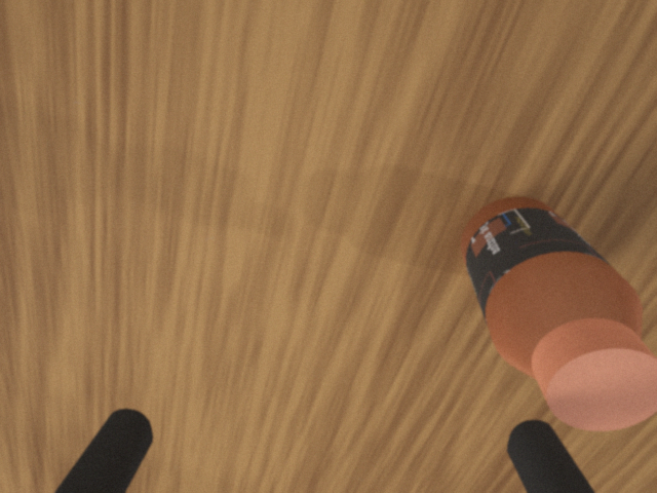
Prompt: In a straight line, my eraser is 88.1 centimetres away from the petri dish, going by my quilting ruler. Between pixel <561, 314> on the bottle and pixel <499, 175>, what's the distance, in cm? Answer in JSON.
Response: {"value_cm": 8.2}

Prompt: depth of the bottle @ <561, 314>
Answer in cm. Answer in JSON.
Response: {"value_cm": 11.7}

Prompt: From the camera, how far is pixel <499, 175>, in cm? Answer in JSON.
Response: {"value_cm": 17.9}

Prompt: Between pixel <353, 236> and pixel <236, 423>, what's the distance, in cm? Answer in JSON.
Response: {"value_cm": 16.8}

